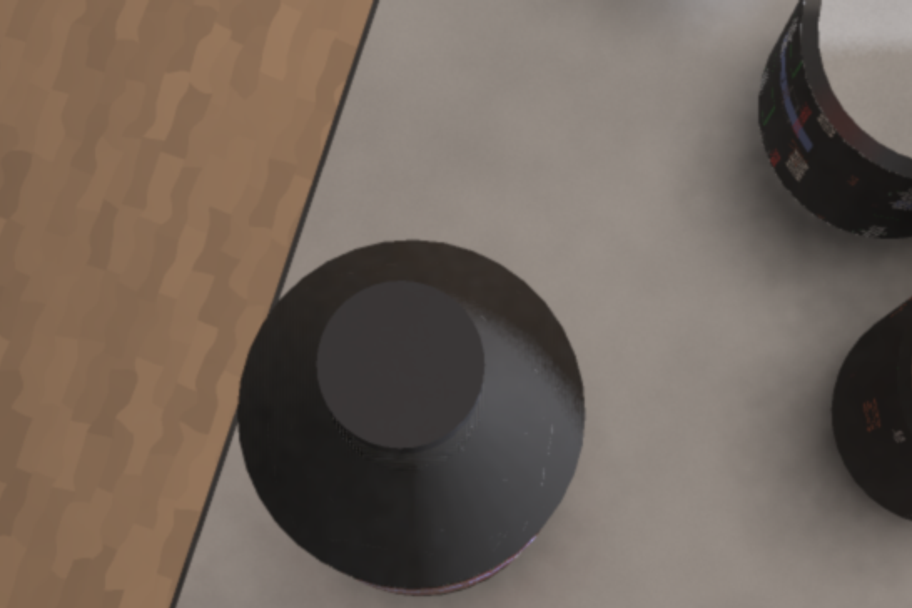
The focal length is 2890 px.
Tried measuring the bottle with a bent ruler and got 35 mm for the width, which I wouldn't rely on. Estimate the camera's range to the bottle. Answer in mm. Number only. 514
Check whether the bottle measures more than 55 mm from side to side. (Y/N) Y.
